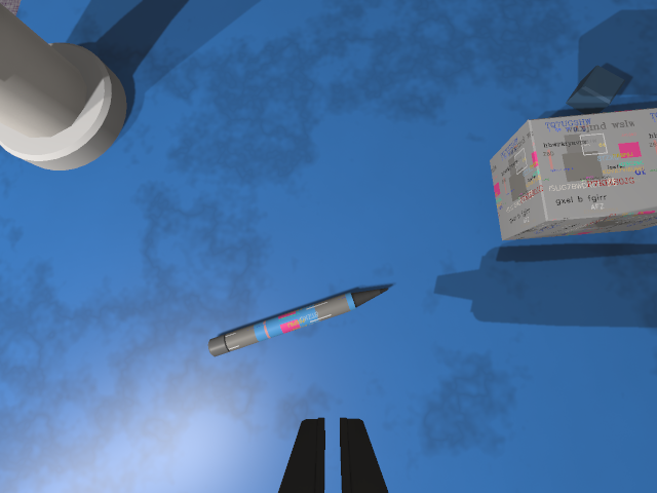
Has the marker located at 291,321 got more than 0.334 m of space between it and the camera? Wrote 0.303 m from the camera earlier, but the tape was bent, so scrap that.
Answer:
no
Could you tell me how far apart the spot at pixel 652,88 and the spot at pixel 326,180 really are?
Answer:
My estimate is 0.228 m.
